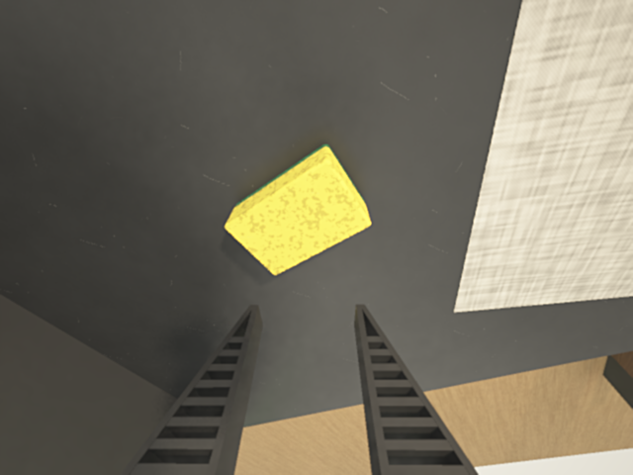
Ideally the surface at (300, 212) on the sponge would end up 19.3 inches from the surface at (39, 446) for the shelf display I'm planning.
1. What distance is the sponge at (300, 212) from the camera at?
7.8 inches
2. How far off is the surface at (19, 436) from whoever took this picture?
11.1 inches
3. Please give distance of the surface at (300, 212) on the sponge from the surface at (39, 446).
15.6 inches
